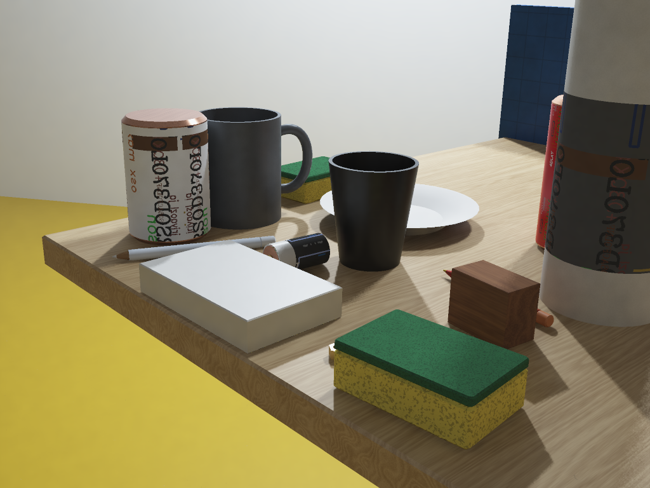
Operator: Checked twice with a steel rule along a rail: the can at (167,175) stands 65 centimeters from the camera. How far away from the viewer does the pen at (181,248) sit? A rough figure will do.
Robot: Approximately 65 centimeters
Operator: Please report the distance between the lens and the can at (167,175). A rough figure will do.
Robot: 65 centimeters
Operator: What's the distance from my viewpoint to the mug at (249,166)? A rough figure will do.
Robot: Approximately 70 centimeters
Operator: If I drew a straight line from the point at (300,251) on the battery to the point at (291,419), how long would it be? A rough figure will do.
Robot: Approximately 18 centimeters
